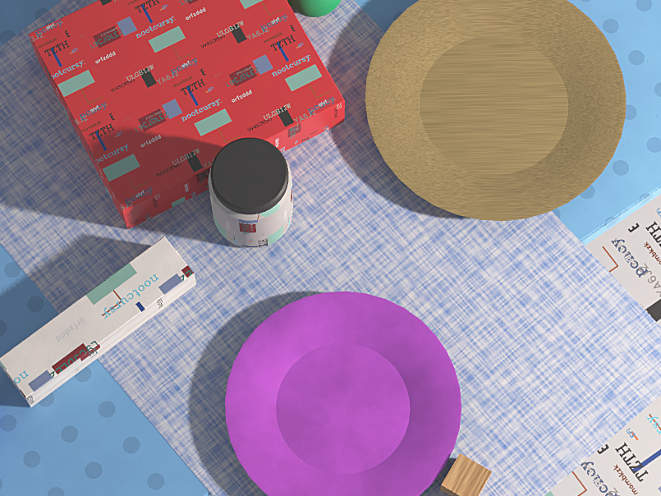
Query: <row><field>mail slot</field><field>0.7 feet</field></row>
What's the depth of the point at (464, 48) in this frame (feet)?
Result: 6.2 feet
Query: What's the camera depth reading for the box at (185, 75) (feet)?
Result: 6 feet
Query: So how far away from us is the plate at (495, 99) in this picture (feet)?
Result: 6.1 feet
